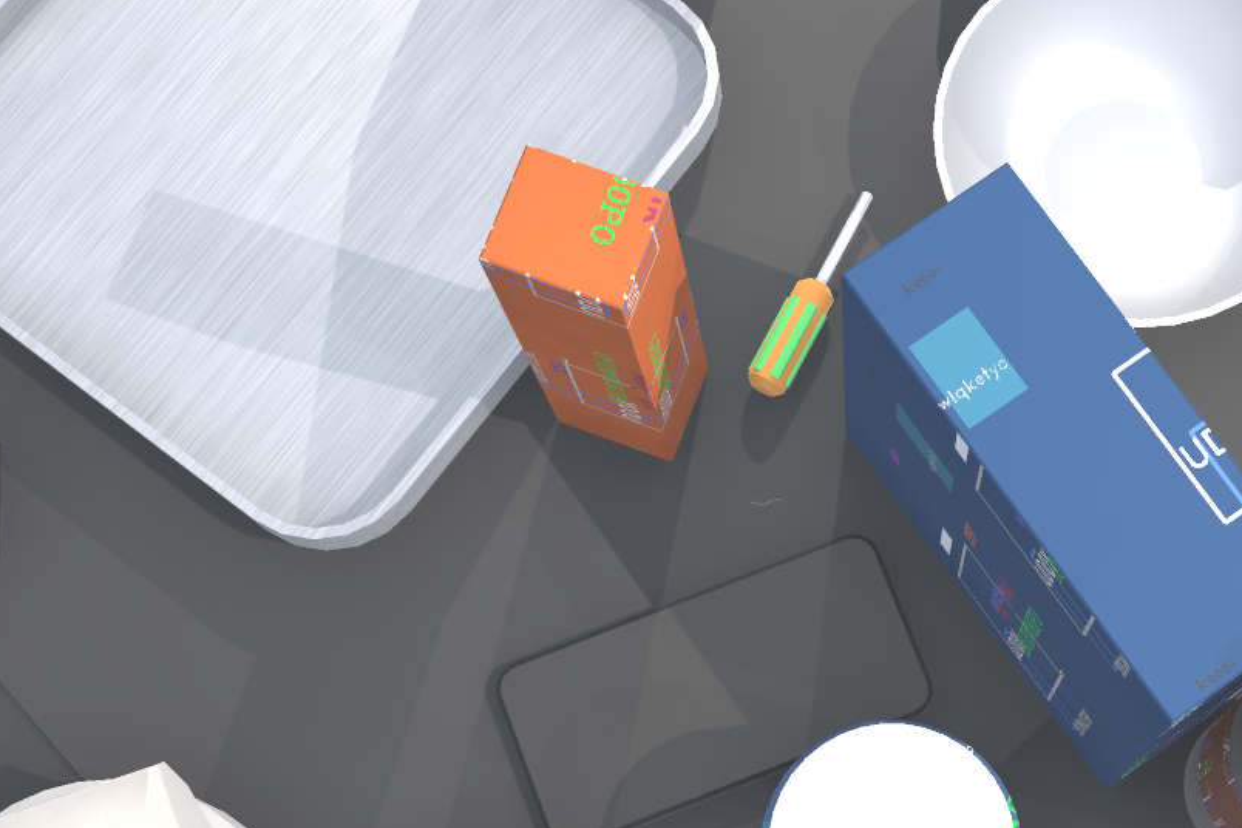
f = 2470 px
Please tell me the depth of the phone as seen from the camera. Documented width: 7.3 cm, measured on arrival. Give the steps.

Physical size ≈ 7.3 cm, as given
Opposite edges: (677, 600), (748, 782)
Size in the image = √((748 - 677)² + (782 - 600)²) = 195 px
Depth = focal length · physical size / size in the image = 2470 · 7.3 / 195 = 92.5 cm
